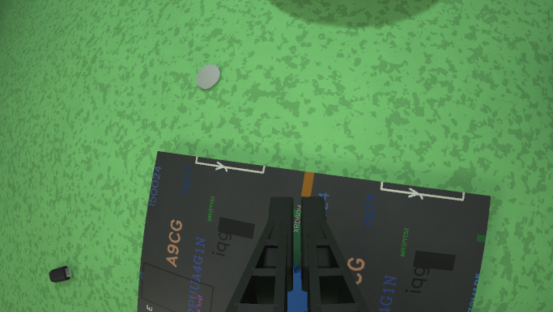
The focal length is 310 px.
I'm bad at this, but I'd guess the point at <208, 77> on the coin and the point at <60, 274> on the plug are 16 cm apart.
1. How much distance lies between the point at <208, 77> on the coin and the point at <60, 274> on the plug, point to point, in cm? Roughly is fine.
~22 cm.
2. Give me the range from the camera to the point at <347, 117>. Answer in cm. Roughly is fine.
~18 cm.
